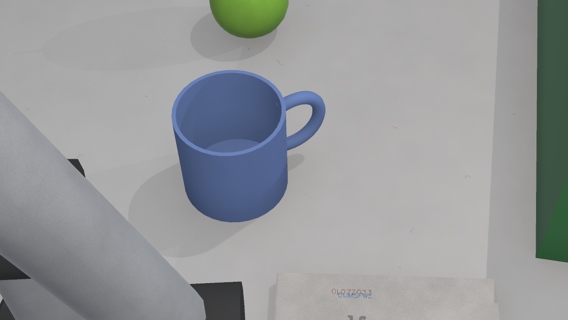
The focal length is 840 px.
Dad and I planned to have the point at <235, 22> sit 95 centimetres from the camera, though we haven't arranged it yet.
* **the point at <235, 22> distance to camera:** 71.7 centimetres
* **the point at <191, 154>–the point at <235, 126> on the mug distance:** 9 centimetres
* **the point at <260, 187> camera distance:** 60.8 centimetres
